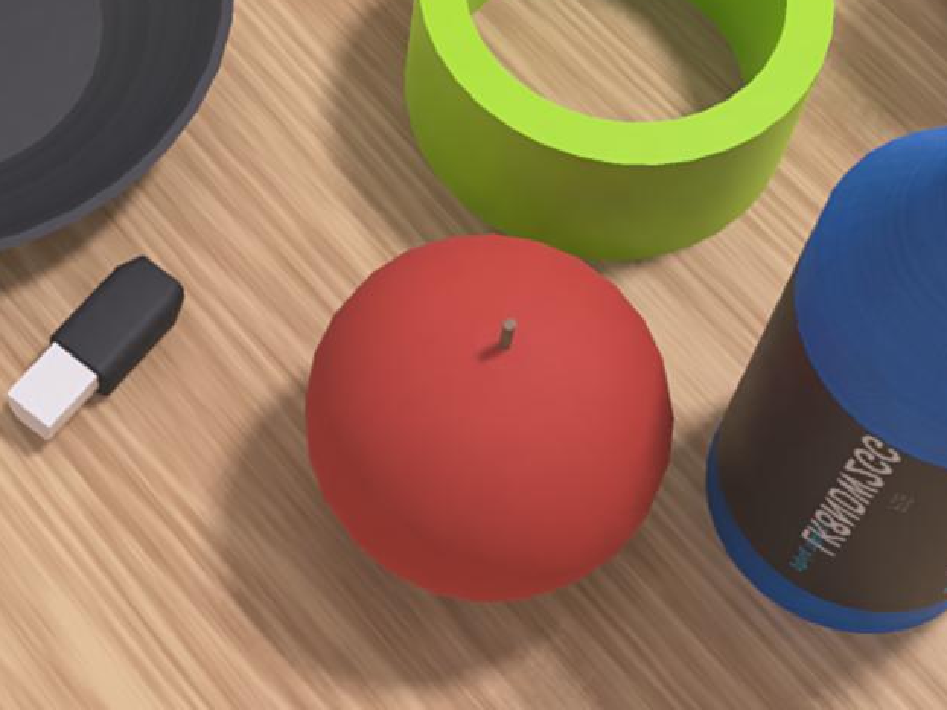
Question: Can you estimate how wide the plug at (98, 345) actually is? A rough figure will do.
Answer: Looks like 2 cm.

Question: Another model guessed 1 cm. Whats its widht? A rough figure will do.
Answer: 2 cm, roughly.

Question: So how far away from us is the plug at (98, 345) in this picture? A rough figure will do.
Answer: Looks like 52 cm.

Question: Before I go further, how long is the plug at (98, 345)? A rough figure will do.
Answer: It's about 5 cm long.

